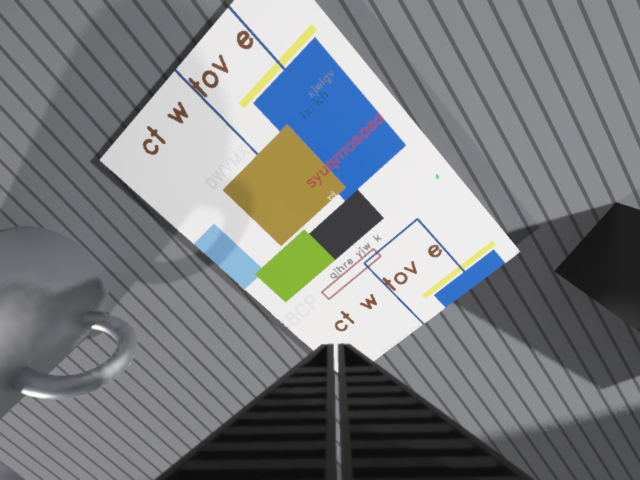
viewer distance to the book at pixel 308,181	0.194 m
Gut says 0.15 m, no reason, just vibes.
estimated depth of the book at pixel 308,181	0.194 m
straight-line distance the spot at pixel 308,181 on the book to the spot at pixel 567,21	0.147 m
